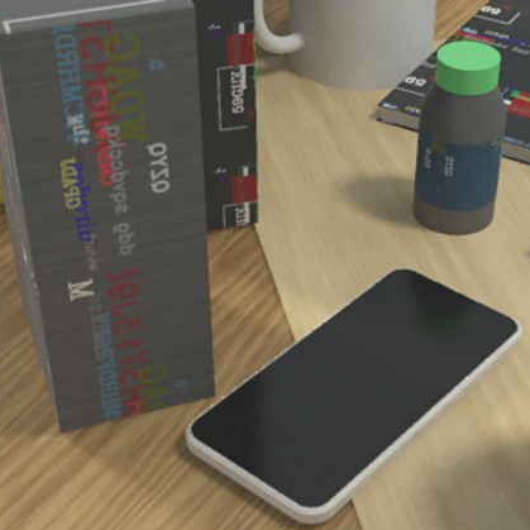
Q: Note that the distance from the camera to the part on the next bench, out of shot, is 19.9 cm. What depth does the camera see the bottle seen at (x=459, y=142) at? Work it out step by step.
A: Actual size ≈ 9.6 cm
Edges: (453, 235), (469, 42)
Size in the image = √((469 − 453)² + (235 − 42)²) = 194 px
Focal length ≈ 1210 px
Depth = focal length × actual size / size in the image = 1210 × 9.6 / 194 = 59.9 cm
